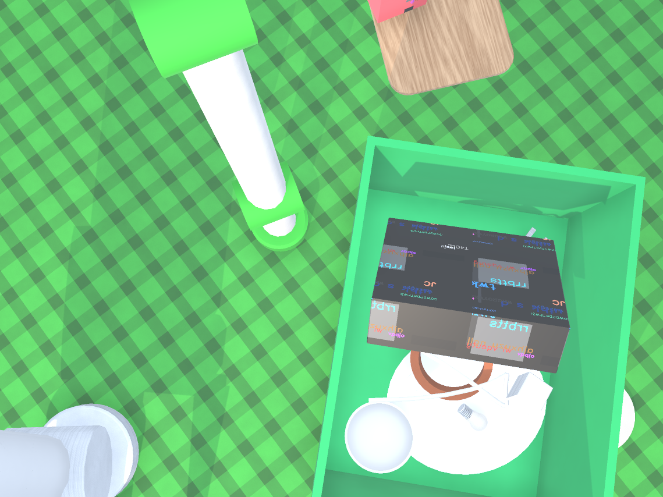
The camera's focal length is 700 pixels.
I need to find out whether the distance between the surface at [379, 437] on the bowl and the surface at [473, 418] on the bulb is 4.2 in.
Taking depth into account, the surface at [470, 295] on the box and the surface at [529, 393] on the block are 5.6 in apart.
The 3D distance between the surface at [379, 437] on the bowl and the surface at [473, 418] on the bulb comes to 4.6 in.
